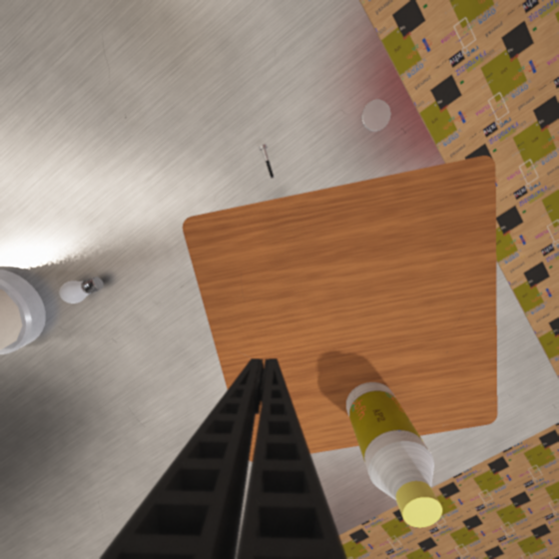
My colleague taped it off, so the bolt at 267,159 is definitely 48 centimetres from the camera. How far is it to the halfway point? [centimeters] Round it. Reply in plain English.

Going by the figure you gave, it's 24 centimetres.

